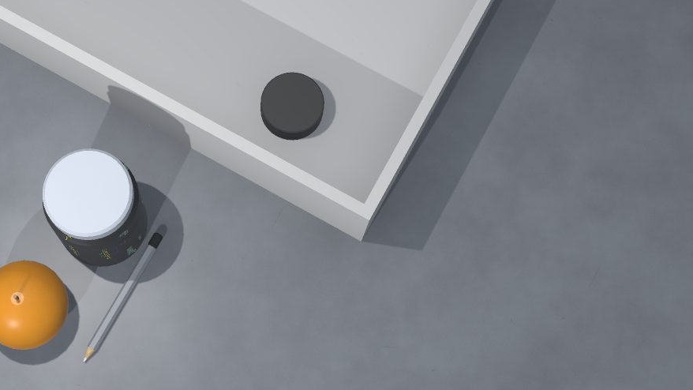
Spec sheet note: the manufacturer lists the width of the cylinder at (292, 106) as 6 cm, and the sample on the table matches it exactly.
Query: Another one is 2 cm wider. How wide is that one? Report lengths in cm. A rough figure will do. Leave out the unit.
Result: 8
